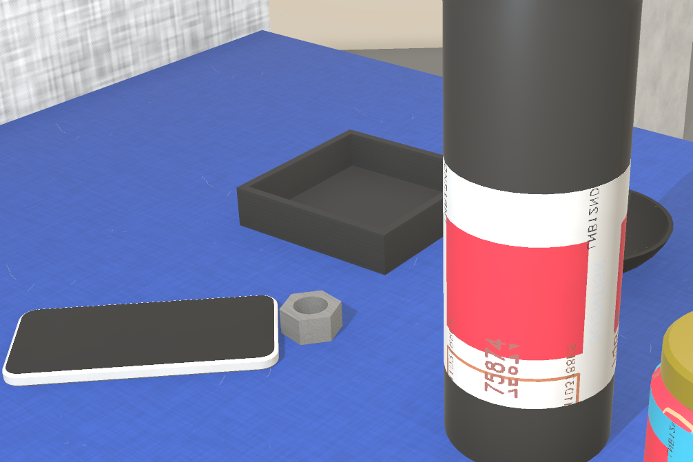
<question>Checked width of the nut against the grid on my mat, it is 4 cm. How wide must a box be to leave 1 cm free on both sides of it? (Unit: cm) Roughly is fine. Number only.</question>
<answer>6</answer>
